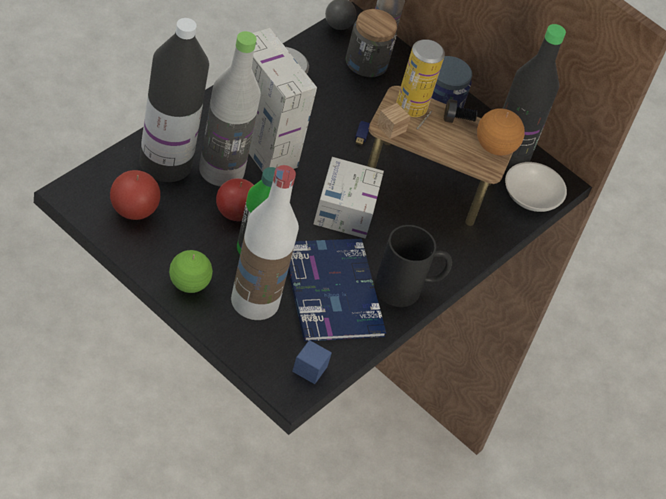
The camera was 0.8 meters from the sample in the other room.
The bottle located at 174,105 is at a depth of 2.6 meters.
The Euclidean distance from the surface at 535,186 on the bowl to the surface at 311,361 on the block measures 0.6 meters.
